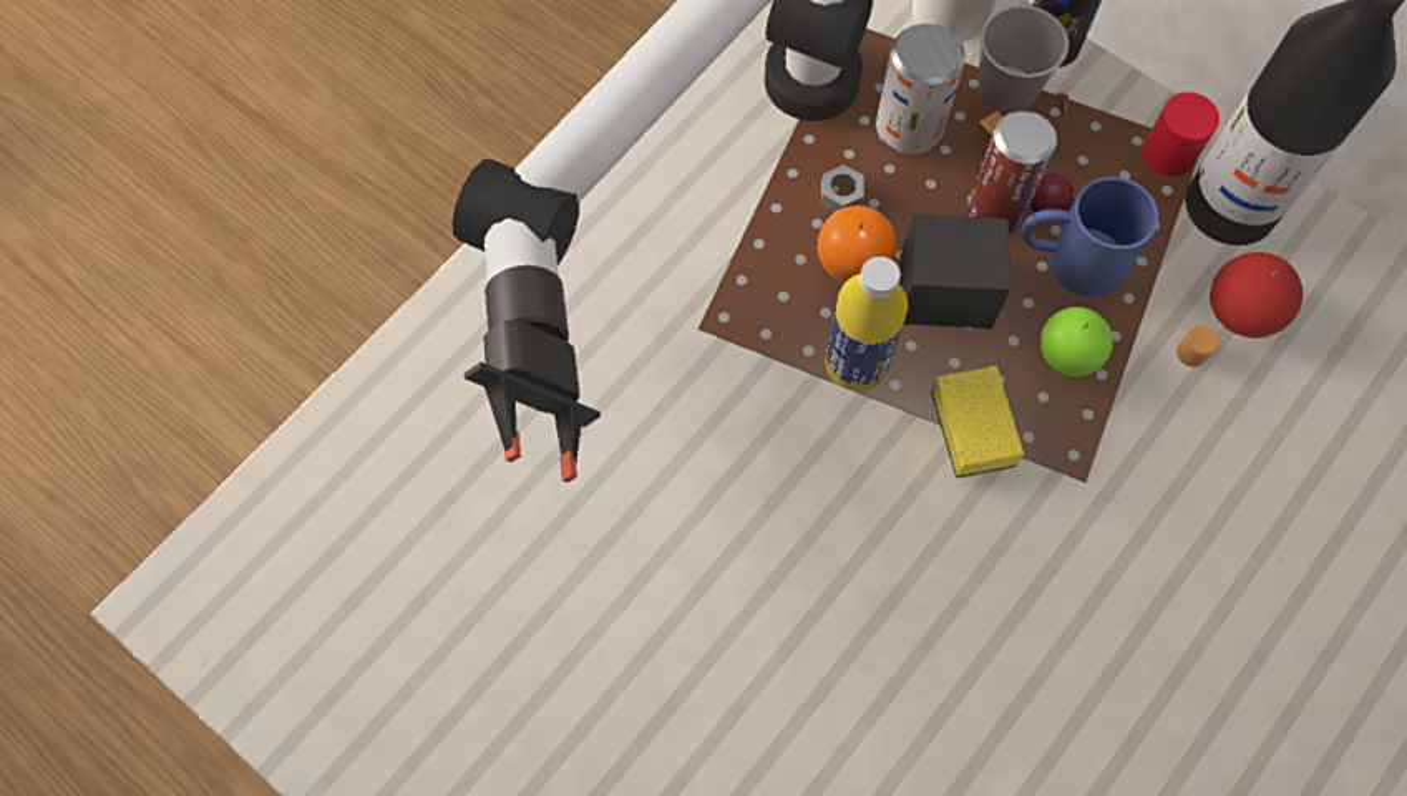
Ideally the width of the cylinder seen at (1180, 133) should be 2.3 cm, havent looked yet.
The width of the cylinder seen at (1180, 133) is 4.9 cm.
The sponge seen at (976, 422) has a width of 6 cm.
